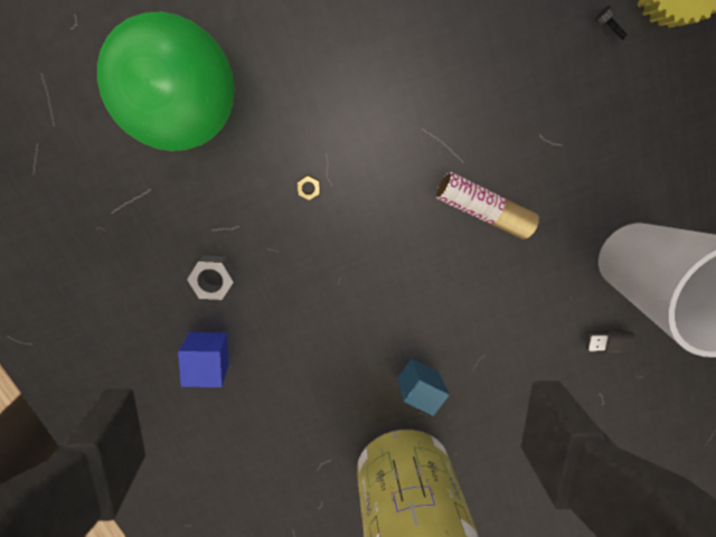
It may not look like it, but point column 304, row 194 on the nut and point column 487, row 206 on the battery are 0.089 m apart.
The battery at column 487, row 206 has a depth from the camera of 0.222 m.
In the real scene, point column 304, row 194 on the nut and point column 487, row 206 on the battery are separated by 0.089 m, point to point.
